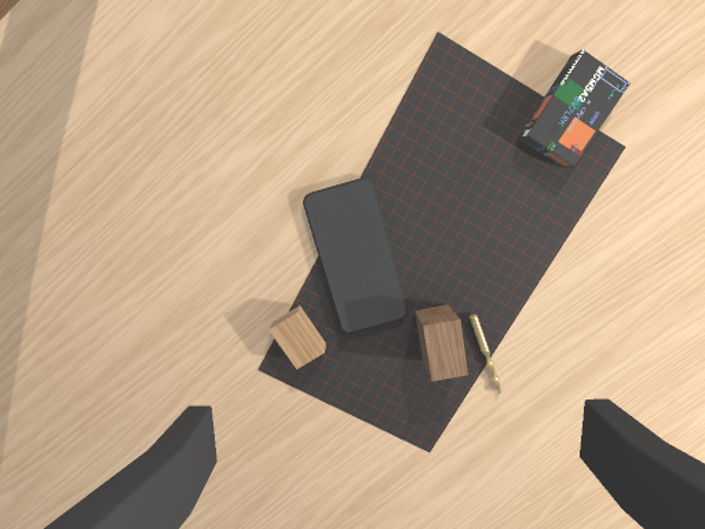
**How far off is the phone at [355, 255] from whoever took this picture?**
~0.396 meters

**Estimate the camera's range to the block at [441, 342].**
~0.376 meters

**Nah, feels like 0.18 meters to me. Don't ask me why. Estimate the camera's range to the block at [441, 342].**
~0.376 meters

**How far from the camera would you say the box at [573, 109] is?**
~0.363 meters

